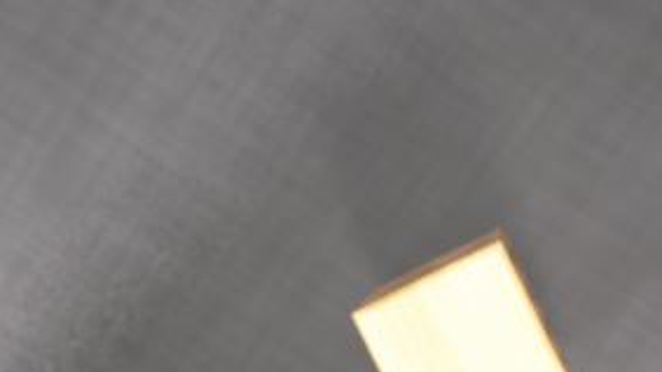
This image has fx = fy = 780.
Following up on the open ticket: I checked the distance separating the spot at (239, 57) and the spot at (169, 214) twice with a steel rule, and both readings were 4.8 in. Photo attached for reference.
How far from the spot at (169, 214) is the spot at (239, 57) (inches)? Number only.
4.8
